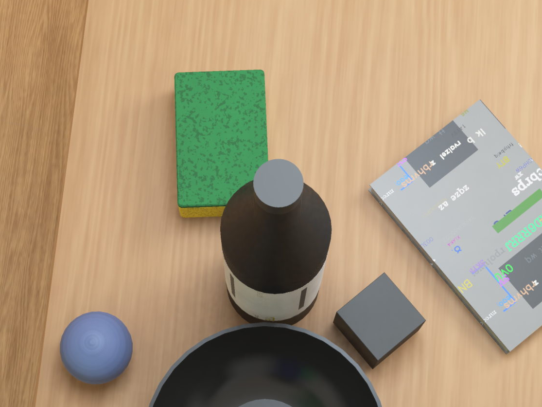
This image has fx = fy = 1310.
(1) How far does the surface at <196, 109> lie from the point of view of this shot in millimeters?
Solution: Around 1071 mm.
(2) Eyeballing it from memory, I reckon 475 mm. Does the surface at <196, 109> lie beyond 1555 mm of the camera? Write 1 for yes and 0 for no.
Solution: 0
